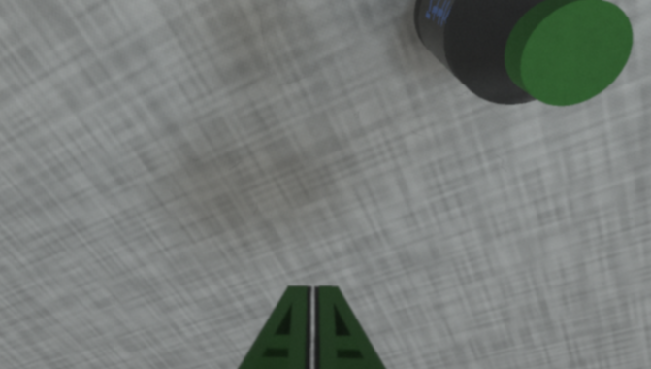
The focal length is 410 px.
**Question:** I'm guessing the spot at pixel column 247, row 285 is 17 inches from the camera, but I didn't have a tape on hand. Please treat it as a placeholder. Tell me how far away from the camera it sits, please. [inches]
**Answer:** 13

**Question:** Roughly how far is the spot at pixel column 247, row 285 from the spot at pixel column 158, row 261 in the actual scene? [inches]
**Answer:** 3

